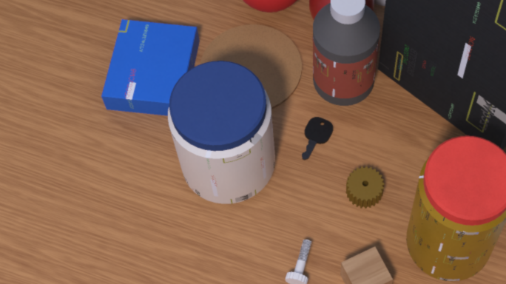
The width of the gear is 1.3 inches.
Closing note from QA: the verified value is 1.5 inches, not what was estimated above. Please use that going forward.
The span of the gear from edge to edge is 1.5 inches.
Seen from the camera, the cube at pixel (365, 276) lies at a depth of 36 inches.
